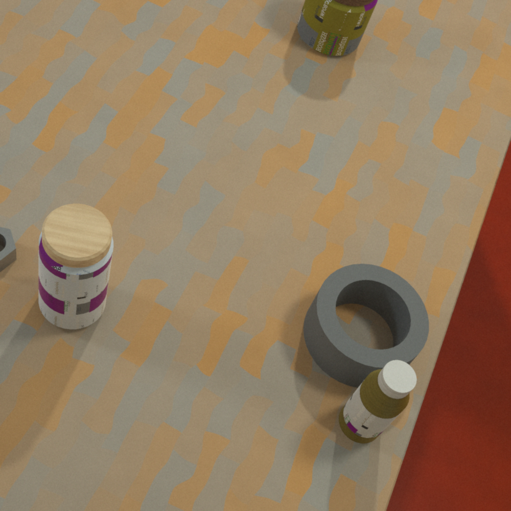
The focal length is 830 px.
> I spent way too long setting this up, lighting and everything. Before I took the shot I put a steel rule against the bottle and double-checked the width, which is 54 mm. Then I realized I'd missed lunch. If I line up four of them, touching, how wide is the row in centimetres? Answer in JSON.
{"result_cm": 21.6}
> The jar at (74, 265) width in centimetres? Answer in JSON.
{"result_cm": 7.9}
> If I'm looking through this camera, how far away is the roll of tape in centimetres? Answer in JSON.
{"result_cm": 111}
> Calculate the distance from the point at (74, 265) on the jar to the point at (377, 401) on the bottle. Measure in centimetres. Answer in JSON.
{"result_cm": 37.1}
